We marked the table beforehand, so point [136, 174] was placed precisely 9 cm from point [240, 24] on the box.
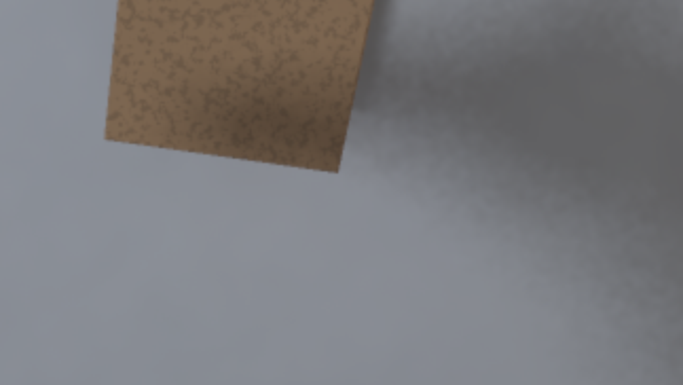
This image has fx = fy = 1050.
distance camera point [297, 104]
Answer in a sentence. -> The depth is 26.2 cm.
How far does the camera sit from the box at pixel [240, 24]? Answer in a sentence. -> It's 25.2 cm away.
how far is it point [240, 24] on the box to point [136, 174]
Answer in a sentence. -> It comes to 9 cm.
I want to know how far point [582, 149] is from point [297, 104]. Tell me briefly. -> Straight line: 10.9 cm.
